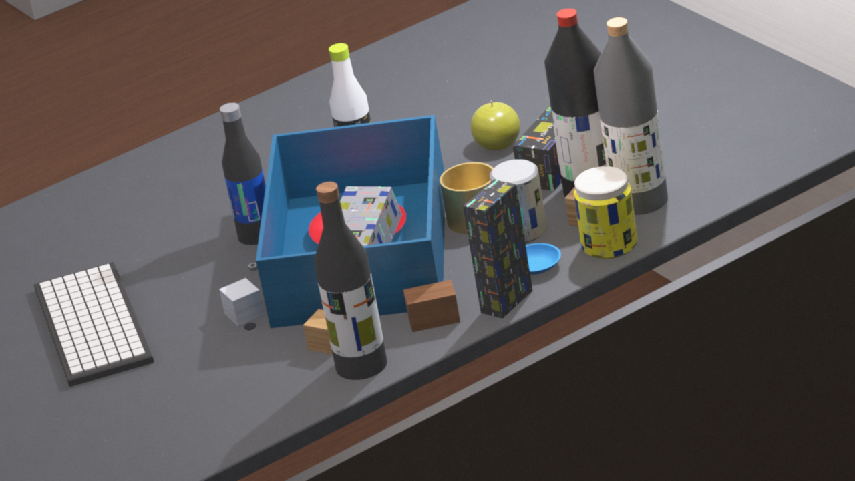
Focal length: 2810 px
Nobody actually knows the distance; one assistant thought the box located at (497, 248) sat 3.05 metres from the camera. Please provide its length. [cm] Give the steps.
Depth ≈ 409.7 cm
Edge pixels: (488, 185), (508, 313)
Span in pixels = √((508 − 488)² + (313 − 185)²) = 130 px
Physical span = depth × span in pixels ÷ focal length = 409.7 × 130 ÷ 2810 = 19.0 cm
